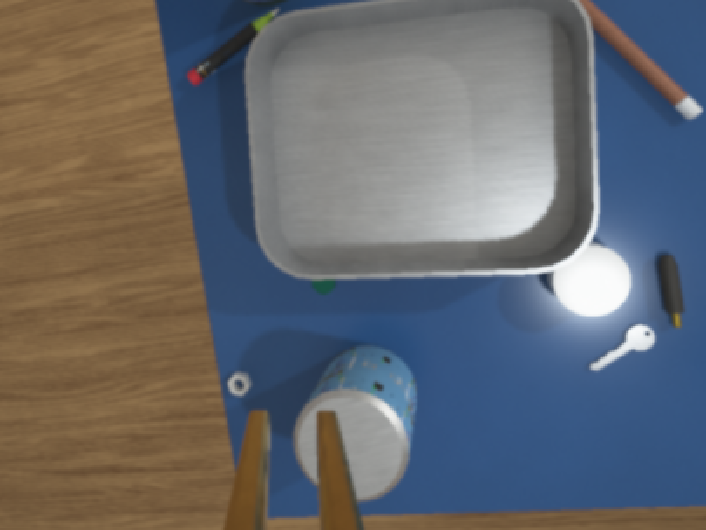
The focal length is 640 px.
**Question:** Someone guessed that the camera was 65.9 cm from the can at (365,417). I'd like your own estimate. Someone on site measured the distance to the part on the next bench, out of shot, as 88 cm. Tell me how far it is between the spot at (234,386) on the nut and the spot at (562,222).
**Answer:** around 28.7 cm

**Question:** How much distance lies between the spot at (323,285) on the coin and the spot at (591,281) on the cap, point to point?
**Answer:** around 19.3 cm

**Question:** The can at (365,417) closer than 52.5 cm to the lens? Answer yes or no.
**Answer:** yes

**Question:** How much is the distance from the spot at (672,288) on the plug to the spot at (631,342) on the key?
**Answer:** around 4.7 cm

